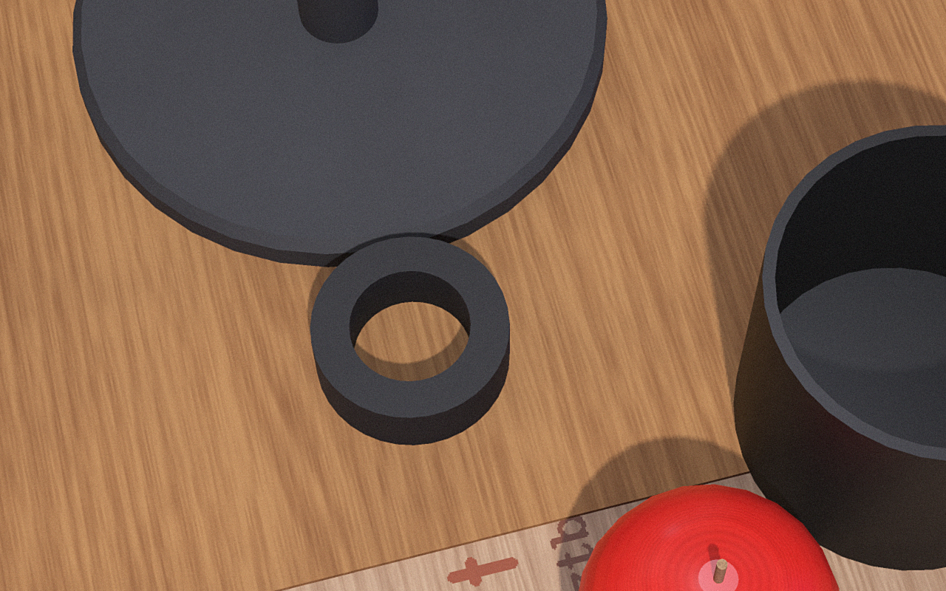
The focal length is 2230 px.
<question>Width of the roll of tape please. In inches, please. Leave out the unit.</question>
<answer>2</answer>
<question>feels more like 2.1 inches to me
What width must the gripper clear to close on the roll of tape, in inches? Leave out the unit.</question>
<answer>2</answer>
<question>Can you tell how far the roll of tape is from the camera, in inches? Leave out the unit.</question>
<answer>23.6</answer>
